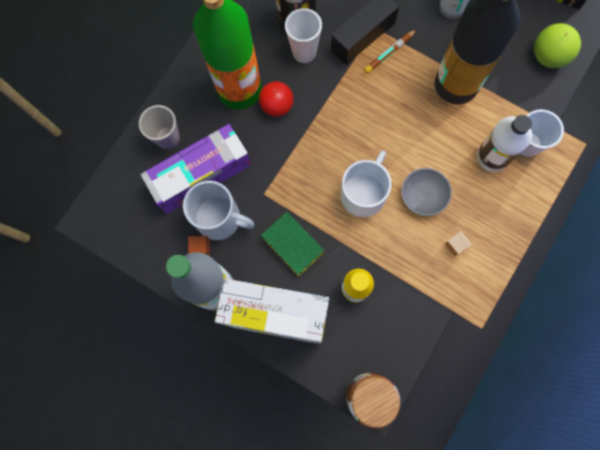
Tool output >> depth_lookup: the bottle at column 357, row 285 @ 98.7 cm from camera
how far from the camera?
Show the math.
Depth ≈ 98.7 cm (as stated)
So the depth is 98.7 cm.
